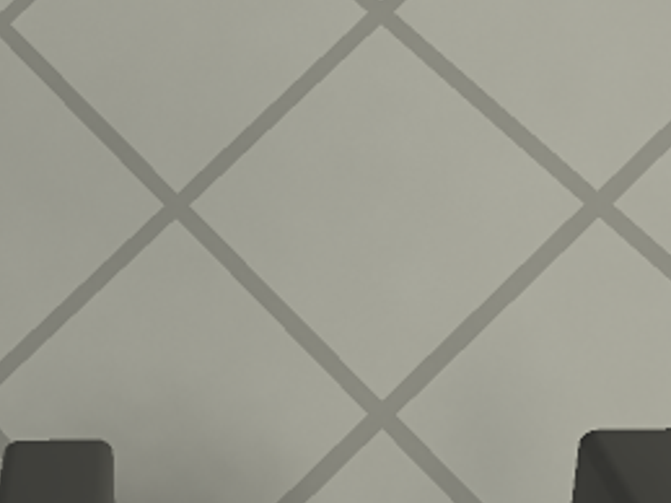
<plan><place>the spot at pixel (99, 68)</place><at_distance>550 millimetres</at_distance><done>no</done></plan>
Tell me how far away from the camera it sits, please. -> About 168 millimetres.
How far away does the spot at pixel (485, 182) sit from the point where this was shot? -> About 162 millimetres.
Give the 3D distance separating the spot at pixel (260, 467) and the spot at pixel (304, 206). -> About 33 millimetres.
